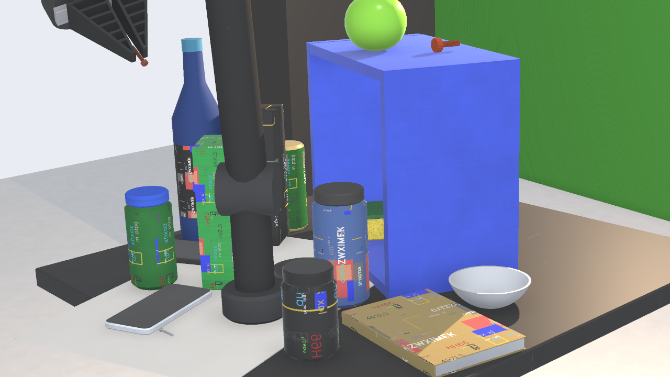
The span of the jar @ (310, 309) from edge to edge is 0.059 metres.
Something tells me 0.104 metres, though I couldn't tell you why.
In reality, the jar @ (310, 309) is 0.059 metres wide.
